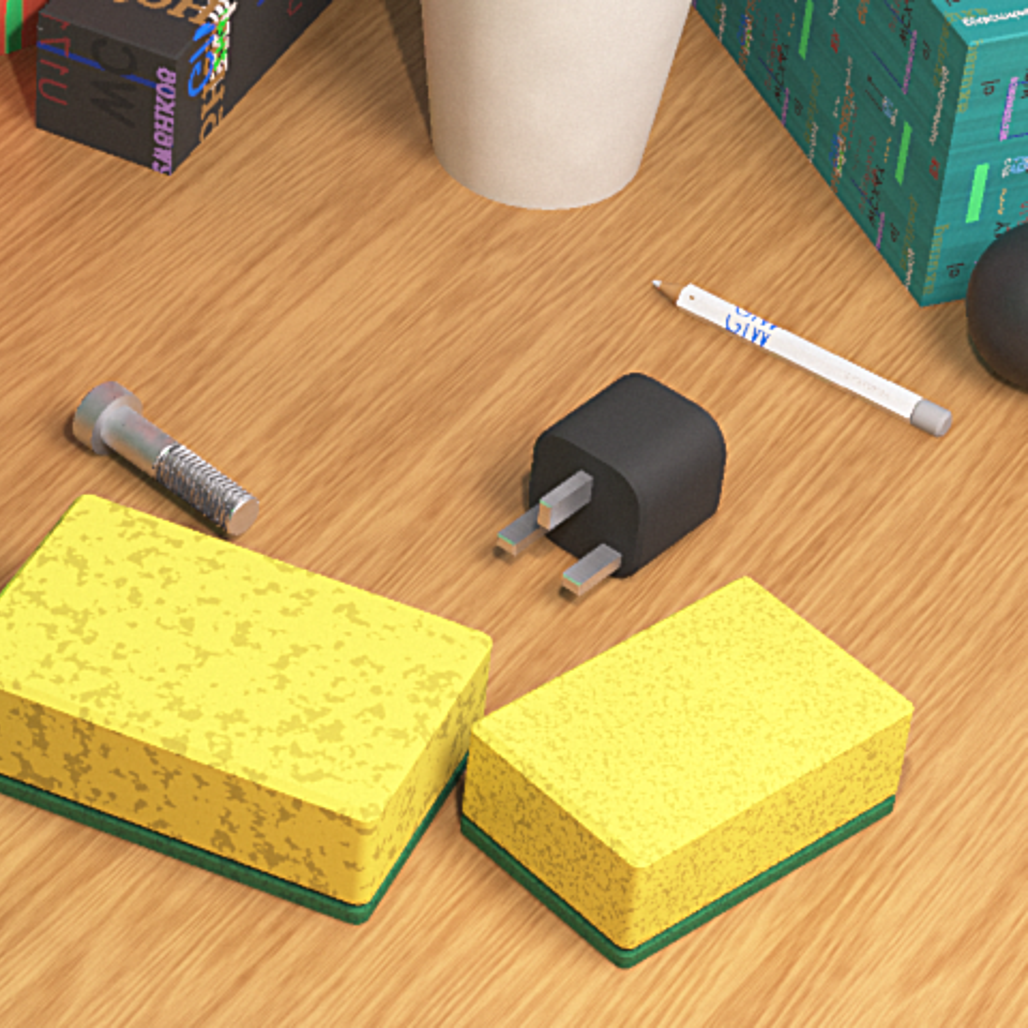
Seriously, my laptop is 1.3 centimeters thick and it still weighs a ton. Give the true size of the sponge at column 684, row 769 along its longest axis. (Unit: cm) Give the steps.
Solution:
Depth ≈ 115.1 cm
Opposite edges: (507, 872), (857, 663)
Size in the image = sqrt((857 - 507)^2 + (872 - 663)^2) = 408 px
Focal length ≈ 4700 px
Actual size = depth * size in the image / focal length = 115.1 * 408 / 4700 = 10.0 cm
